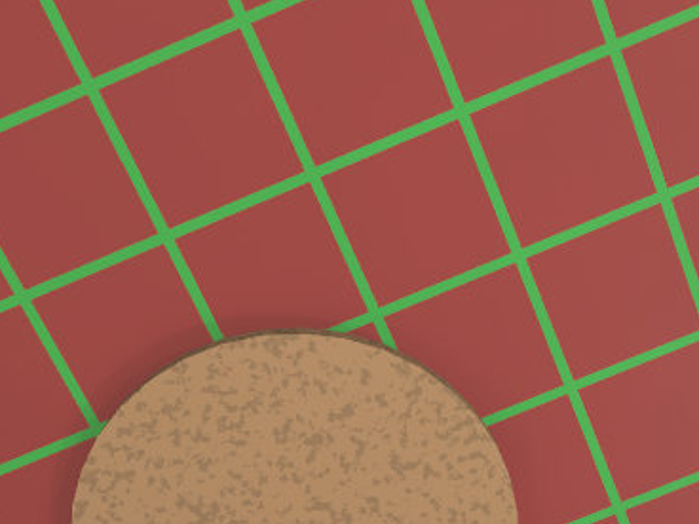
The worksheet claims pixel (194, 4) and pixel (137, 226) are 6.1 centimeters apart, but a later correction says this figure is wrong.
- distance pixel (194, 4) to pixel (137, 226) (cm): 4.6
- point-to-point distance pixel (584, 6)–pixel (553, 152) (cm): 3
